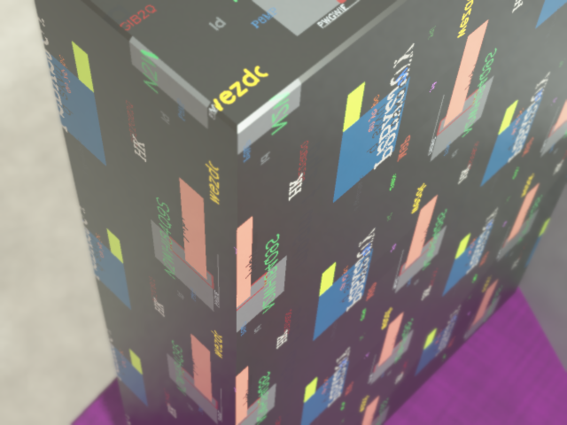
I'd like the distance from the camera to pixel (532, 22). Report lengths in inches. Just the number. 10.4
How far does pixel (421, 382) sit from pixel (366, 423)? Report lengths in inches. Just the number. 1.7
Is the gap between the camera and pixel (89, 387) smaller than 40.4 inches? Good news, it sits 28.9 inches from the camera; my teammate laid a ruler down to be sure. yes
